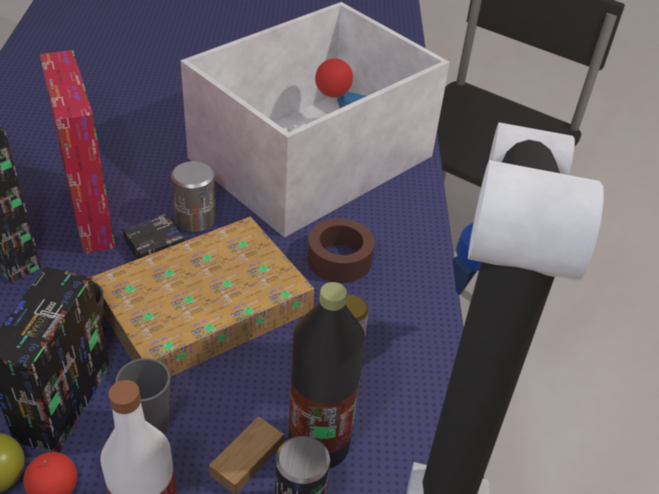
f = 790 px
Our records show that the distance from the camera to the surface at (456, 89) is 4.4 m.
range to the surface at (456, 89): 4.4 m
